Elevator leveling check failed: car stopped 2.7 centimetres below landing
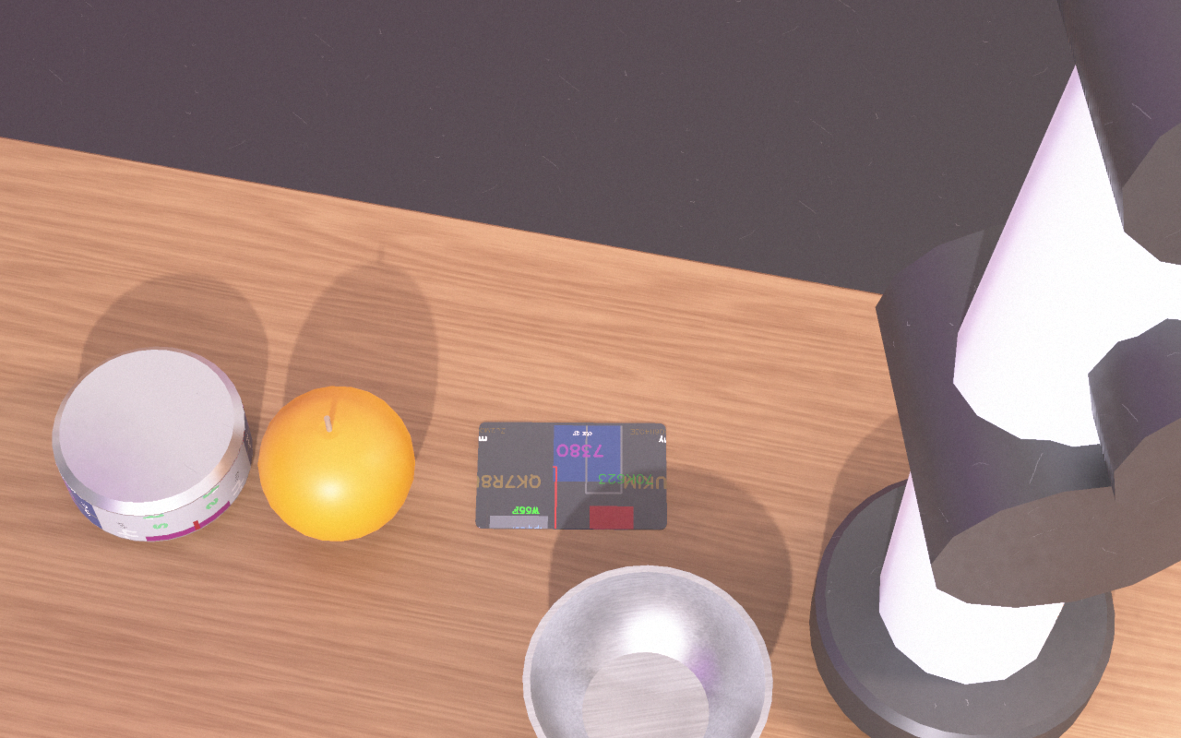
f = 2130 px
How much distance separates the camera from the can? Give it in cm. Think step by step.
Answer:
True size ≈ 8.3 cm
Edges: (64, 481), (242, 407)
Apparent size = √((242 - 64)² + (481 - 407)²) = 193 px
Depth = focal length · true size / apparent size = 2130 · 8.3 / 193 = 91.6 cm
